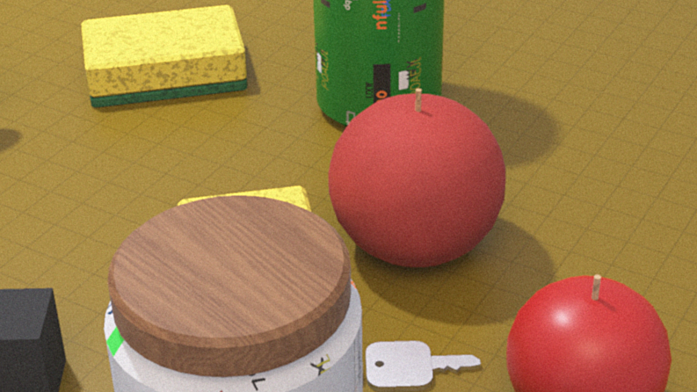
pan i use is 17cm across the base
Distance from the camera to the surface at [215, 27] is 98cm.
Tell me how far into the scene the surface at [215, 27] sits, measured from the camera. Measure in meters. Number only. 0.98
